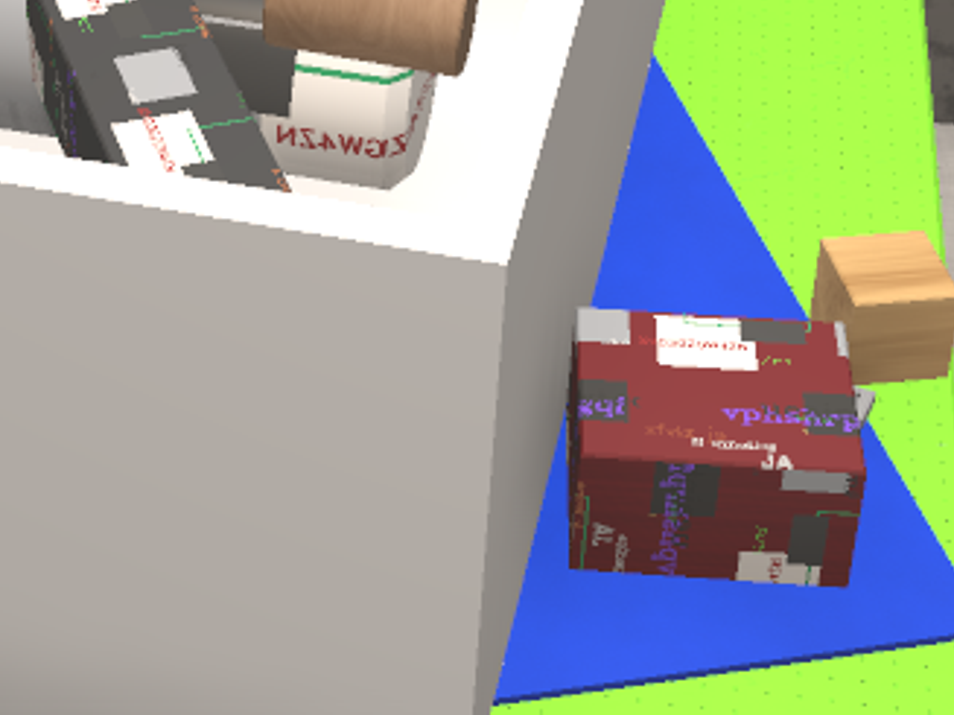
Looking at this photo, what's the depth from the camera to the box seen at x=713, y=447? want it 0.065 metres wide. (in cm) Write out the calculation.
Actual size: about 7.5 cm
Edges: (567, 438), (862, 456)
Apparent size = sqrt((862 - 567)^2 + (456 - 438)^2) = 296 px
Focal length: about 3000 px
Depth = focal length * actual size / apparent size = 3000 * 7.5 / 296 = 76.0 cm
